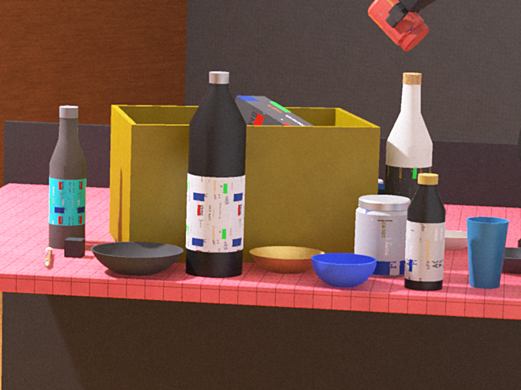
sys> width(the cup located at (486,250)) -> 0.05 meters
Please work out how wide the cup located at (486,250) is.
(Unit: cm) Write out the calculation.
Actual size ~ 5.0 cm (from the question)
So the width is 5.0 cm.
